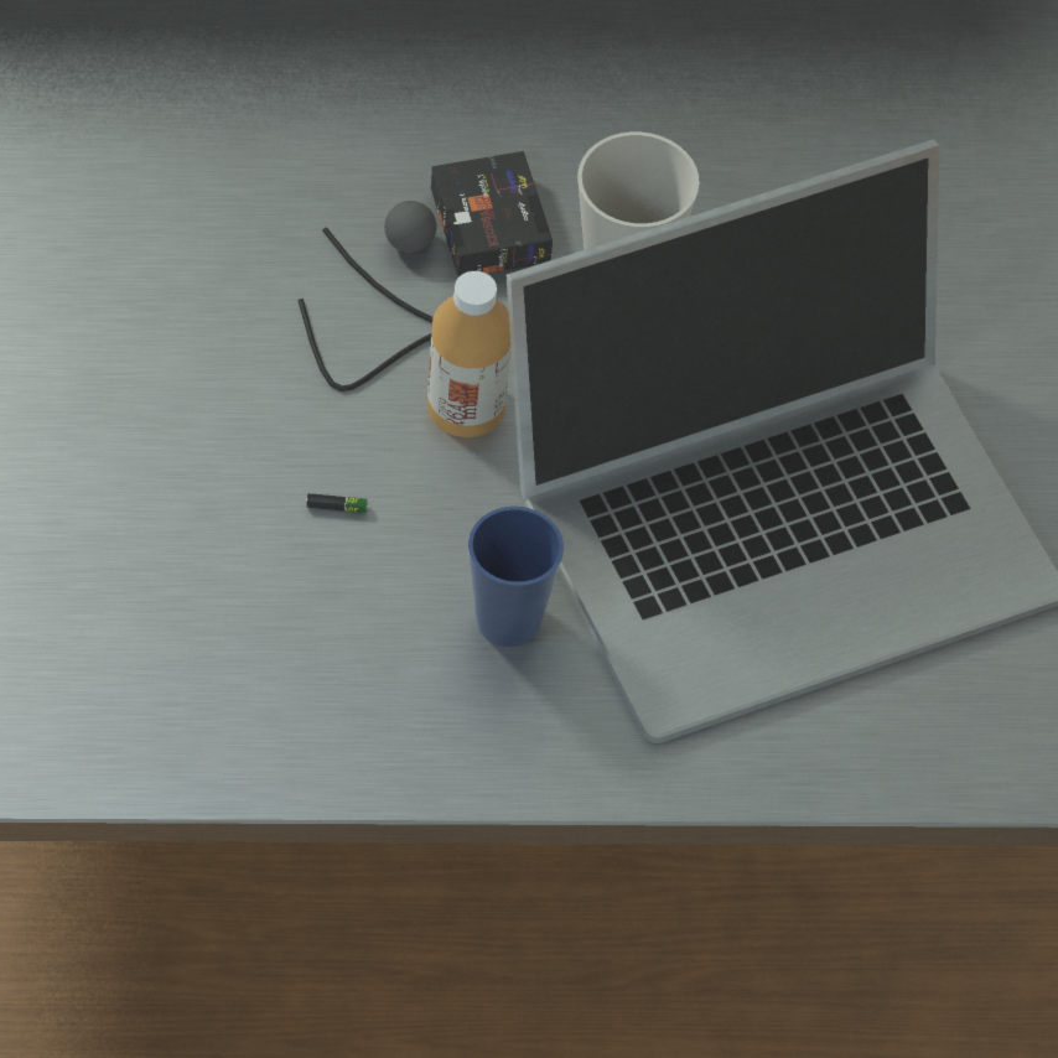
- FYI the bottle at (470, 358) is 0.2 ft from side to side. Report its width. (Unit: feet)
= 0.2
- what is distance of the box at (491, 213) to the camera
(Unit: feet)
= 11.3
